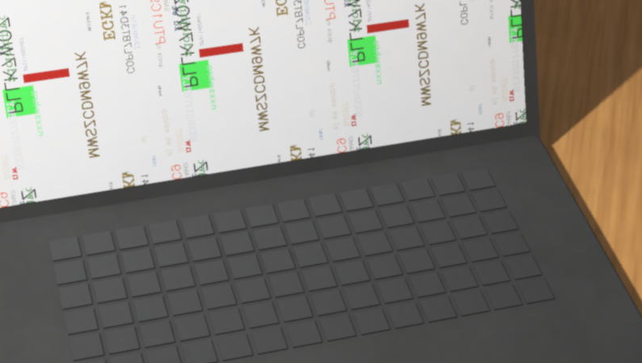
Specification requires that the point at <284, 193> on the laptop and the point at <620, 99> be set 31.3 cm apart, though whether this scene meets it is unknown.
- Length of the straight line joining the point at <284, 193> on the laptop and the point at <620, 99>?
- 24.2 cm or so.
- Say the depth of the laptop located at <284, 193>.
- About 92.5 cm from the camera.
